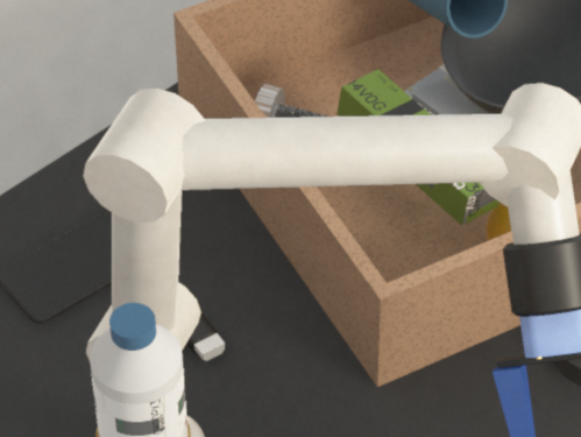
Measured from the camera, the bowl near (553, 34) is 7.1 feet away.
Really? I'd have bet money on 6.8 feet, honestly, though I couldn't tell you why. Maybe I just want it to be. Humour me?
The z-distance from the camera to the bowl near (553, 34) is 7.1 feet.
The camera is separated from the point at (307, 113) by 6.9 feet.
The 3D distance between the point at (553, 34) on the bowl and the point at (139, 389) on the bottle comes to 2.8 feet.
